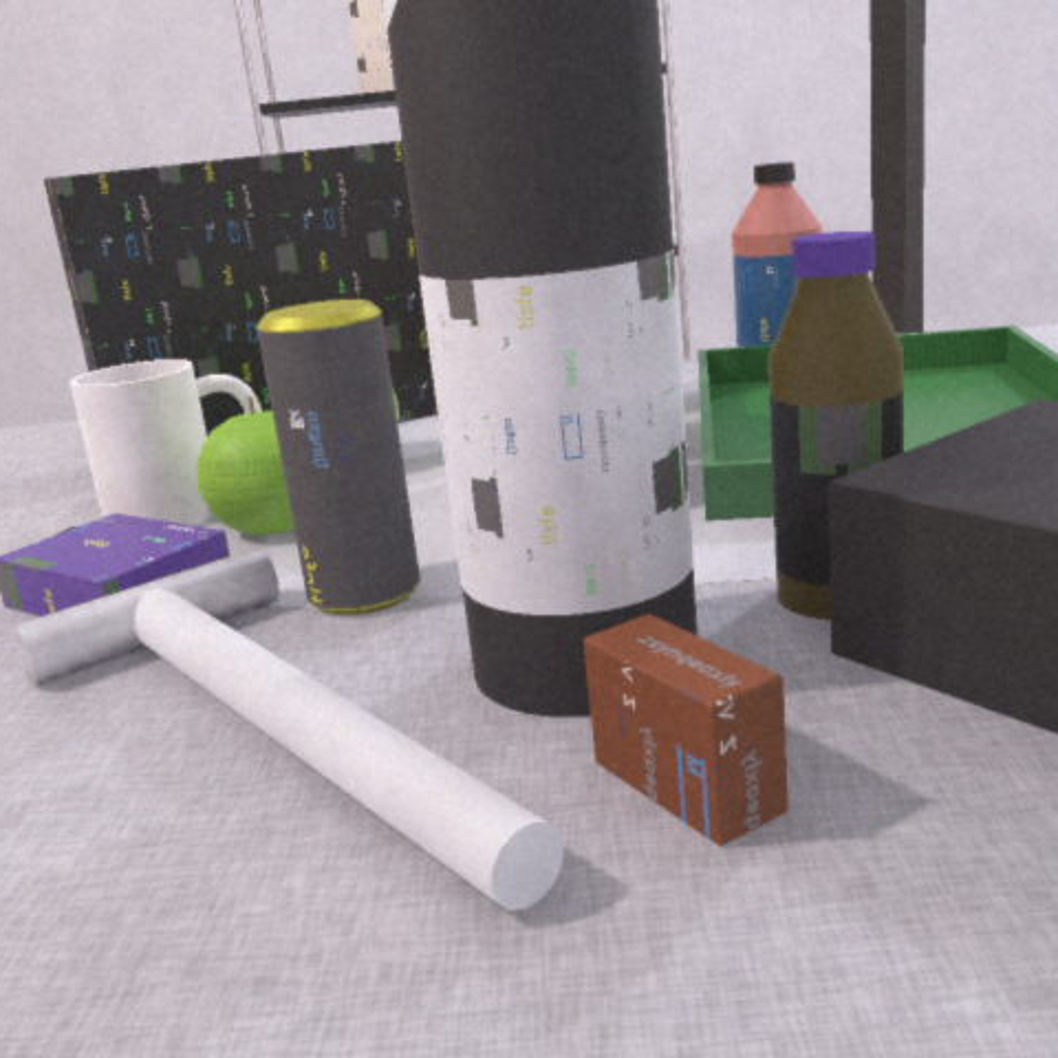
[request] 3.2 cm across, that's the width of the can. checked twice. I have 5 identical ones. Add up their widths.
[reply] 16 cm
